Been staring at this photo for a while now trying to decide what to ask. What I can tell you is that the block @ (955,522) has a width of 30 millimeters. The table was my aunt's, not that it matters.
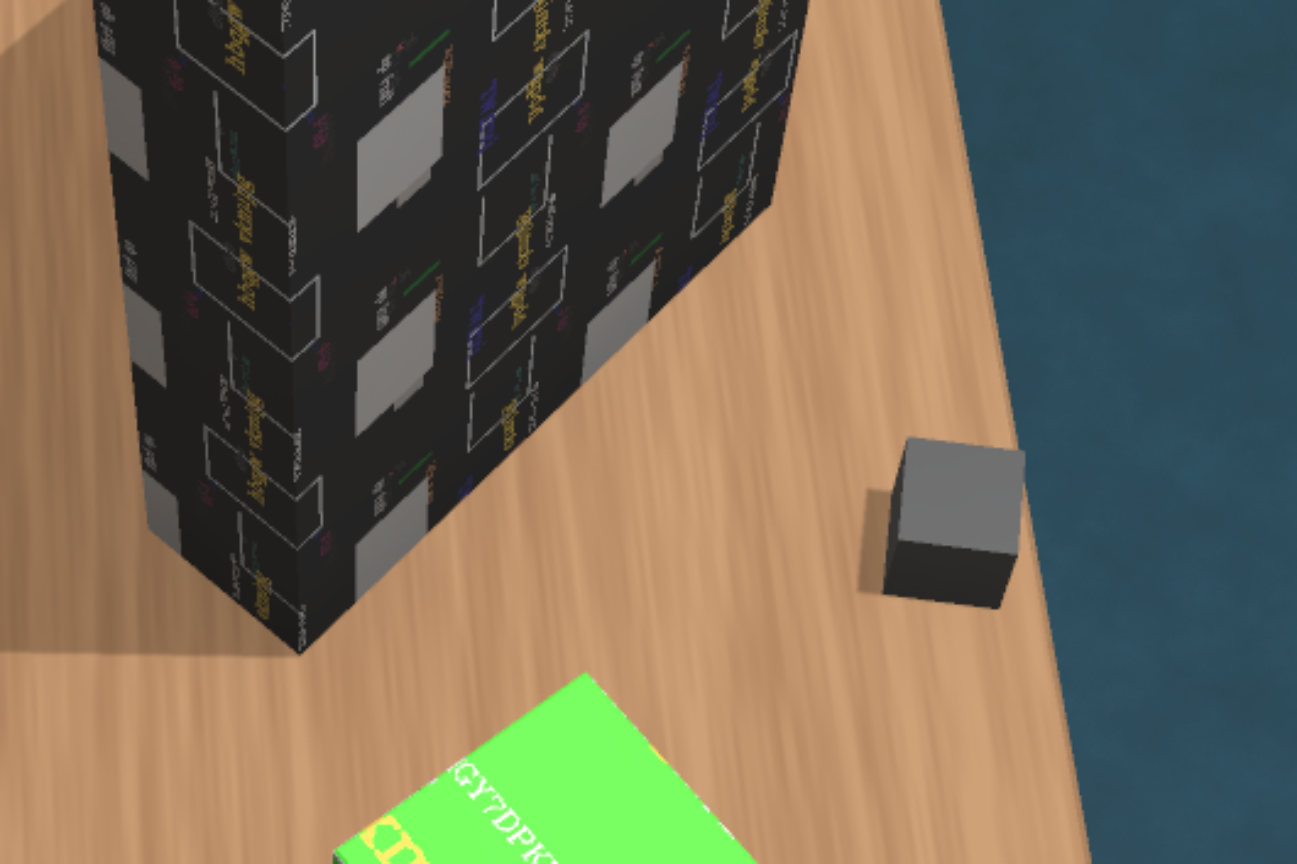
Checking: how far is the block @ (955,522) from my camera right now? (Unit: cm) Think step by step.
Actual size ~ 3.0 cm (from the question)
Edges: (891, 515), (1020, 531)
Apparent size = sqrt((1020 - 891)**2 + (531 - 515)**2) = 130 px
Focal length ~ 3610 px
Distance from the camera = focal length * actual size / apparent size = 3610 * 3.0 / 130 = 83.3 cm
